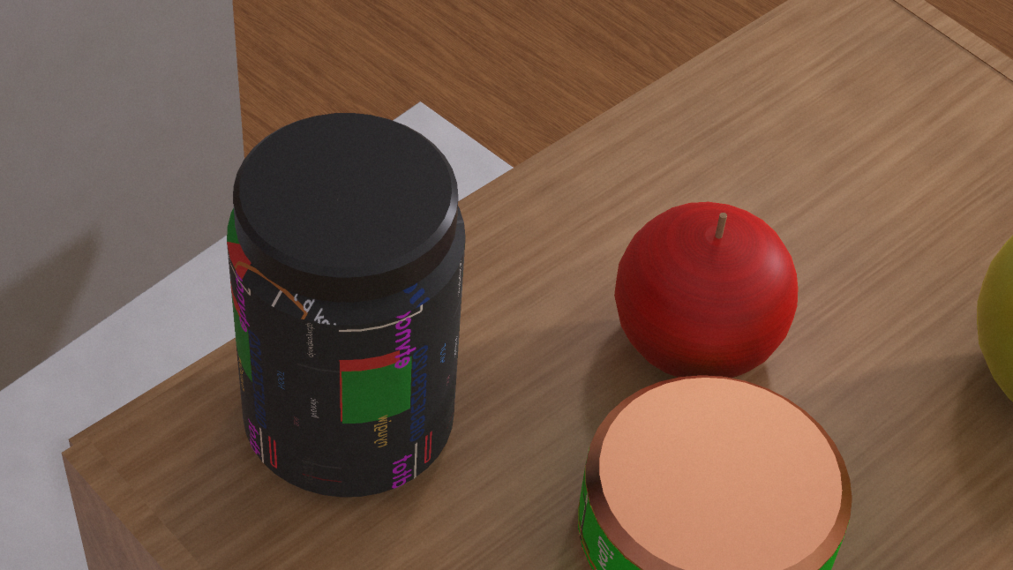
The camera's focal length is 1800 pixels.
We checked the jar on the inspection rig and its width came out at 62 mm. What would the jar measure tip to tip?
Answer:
114 mm
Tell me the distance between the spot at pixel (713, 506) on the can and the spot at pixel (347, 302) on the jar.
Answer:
121 mm
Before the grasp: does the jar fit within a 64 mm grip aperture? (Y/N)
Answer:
Y
